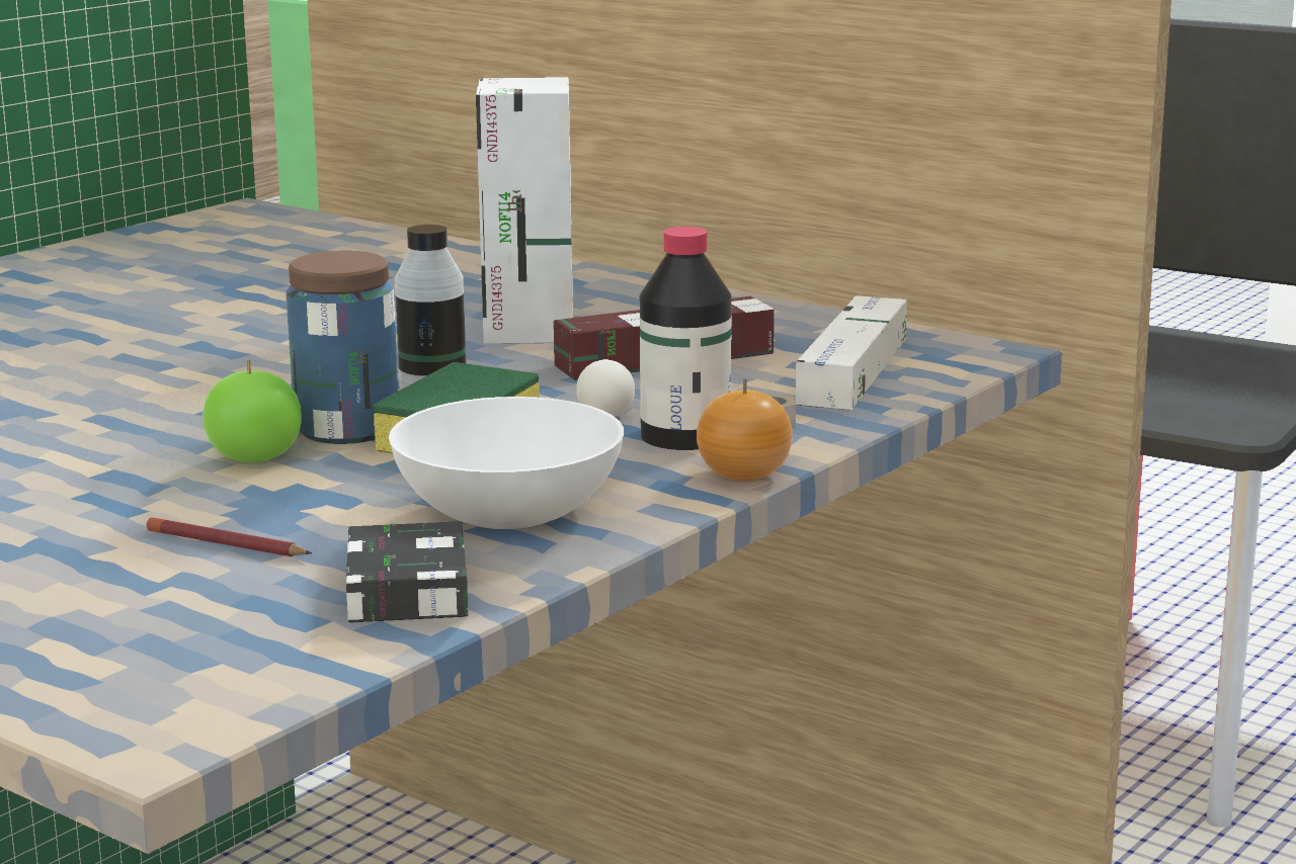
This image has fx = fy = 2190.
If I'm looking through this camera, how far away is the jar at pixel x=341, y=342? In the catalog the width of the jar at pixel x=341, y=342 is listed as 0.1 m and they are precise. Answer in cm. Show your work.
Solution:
Actual size = 10.0 cm (given)
Edge pixels: (289, 350), (395, 344)
Size in pixels = sqrt((395 - 289)^2 + (350 - 344)^2) = 106 px
Depth = focal length * actual size / size in pixels = 2190 * 10.0 / 106 = 206.6 cm
